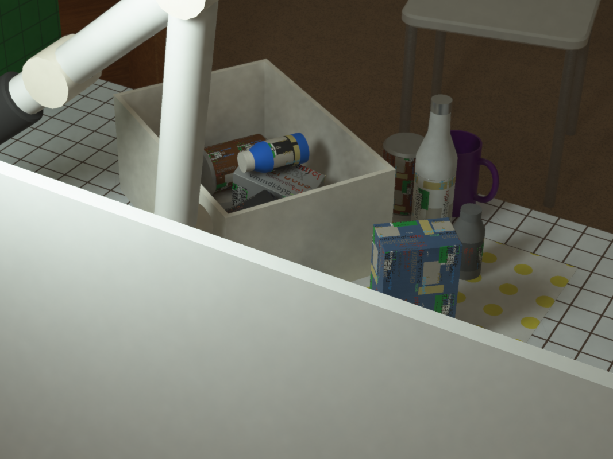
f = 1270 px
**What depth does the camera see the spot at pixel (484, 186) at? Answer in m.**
3.22 m

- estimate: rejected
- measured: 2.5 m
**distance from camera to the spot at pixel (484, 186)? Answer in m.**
2.5 m

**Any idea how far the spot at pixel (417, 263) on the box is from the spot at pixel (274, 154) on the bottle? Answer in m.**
0.25 m

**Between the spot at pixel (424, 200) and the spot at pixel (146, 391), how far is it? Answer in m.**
0.47 m

